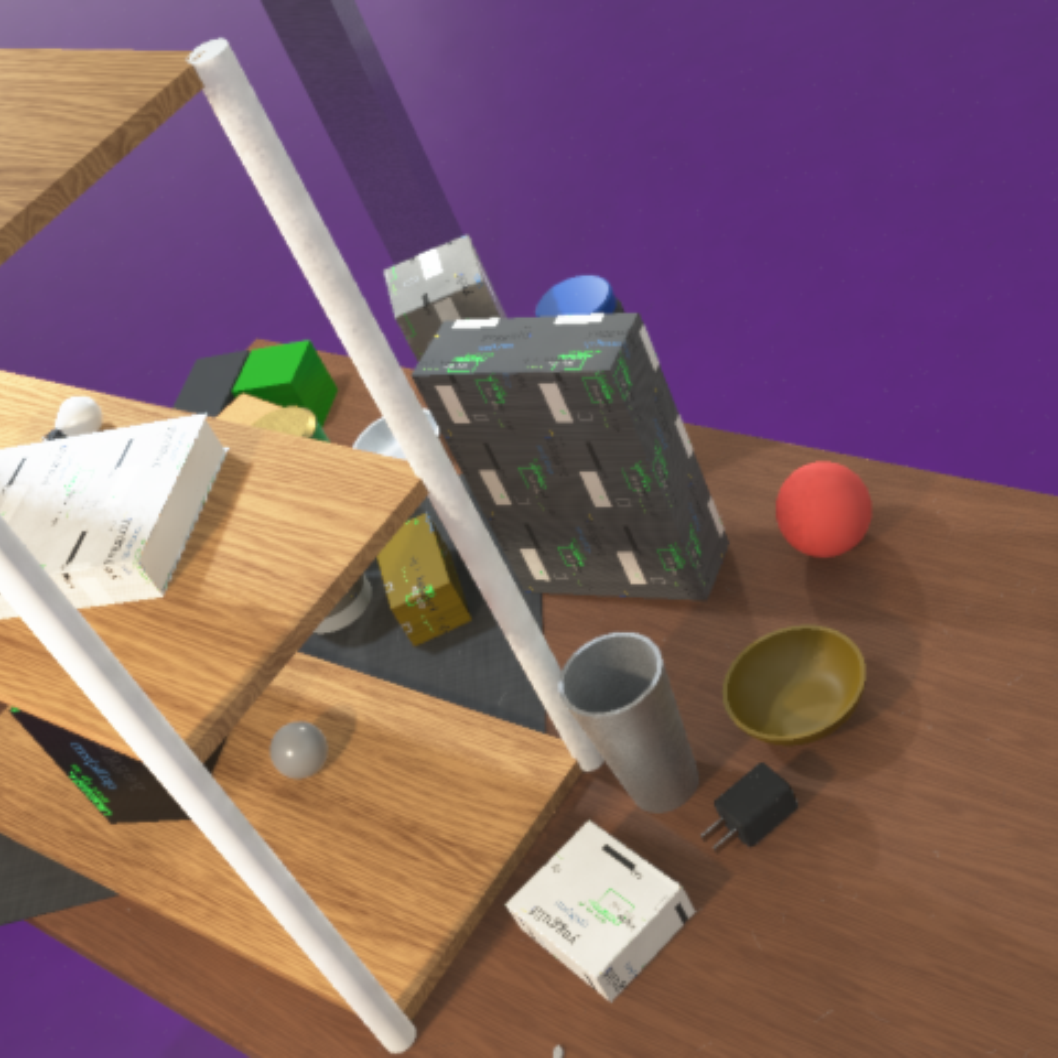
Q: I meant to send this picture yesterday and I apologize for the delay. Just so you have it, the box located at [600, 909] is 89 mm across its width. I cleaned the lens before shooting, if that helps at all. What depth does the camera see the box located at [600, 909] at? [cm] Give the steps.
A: Actual span = 8.9 cm (your figure)
Opposite edges: (550, 859), (653, 955)
Apparent span = sqrt((653 - 550)^2 + (955 - 859)^2) = 141 px
Focal length ≈ 1610 px
Depth = focal length * actual span / apparent span = 1610 * 8.9 / 141 = 101.6 cm
